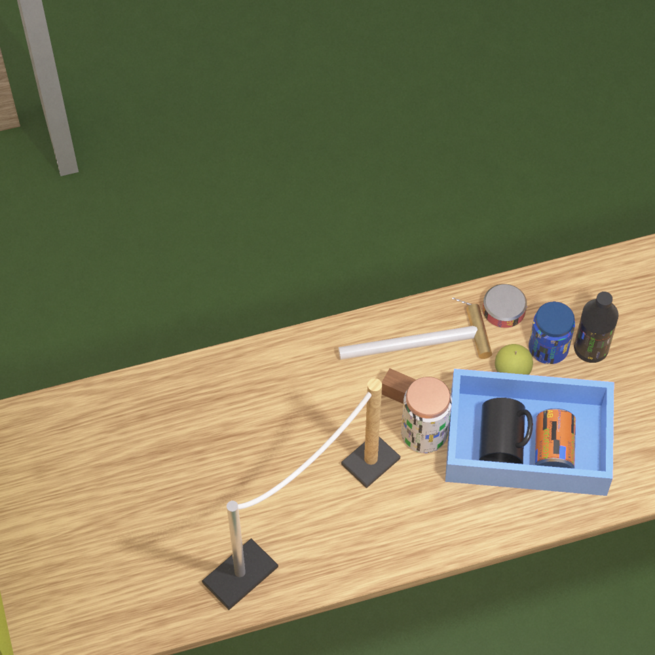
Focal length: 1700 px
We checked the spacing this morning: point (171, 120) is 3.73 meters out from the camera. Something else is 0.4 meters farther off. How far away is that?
That comes to 4.13 meters.

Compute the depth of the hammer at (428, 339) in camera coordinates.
That's 2.66 meters.

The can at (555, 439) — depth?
2.52 meters from the camera.

